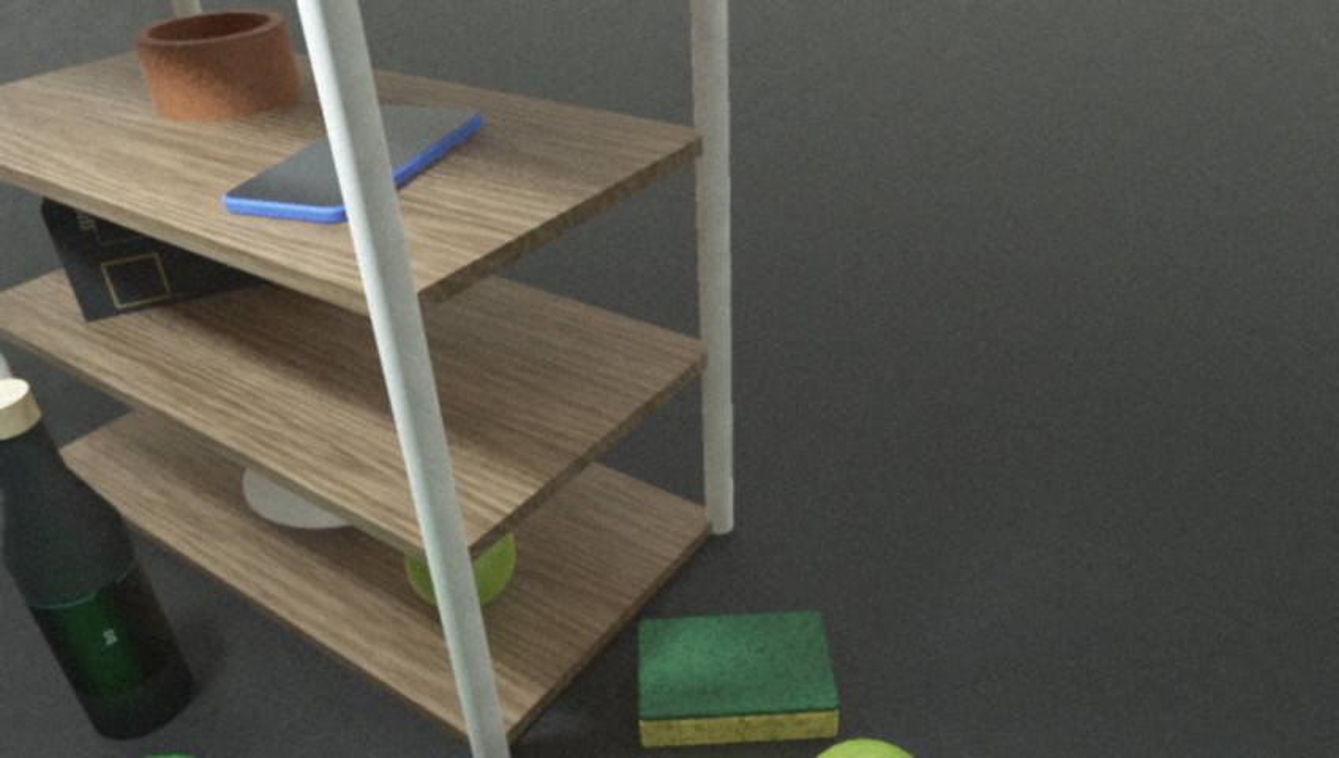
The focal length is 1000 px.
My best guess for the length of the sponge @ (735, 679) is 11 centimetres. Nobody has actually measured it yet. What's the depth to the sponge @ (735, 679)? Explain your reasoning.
True span: about 11.4 cm
Opposite edges: (638, 683), (832, 673)
Apparent span = sqrt((832 - 638)^2 + (683 - 673)^2) = 194 px
Depth = focal length * true span / apparent span = 1000 * 11.4 / 194 = 58.8 cm
